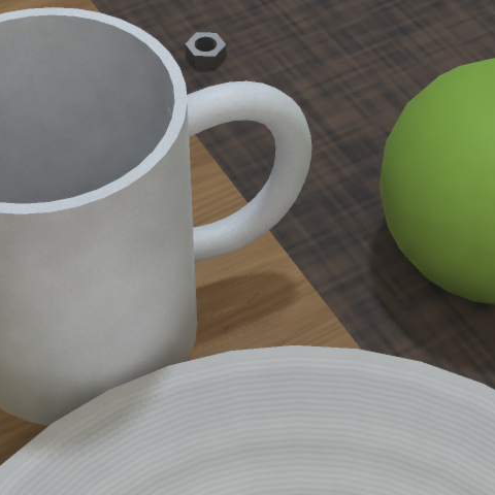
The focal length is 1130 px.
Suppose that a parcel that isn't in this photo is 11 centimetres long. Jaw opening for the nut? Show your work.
Depth ≈ 40.7 cm
Endpoints: (186, 51), (225, 51)
Size in pixels = 225 − 186 = 39 px
Actual size = depth × size in pixels / focal length = 40.7 × 39 / 1130 = 1.4 cm
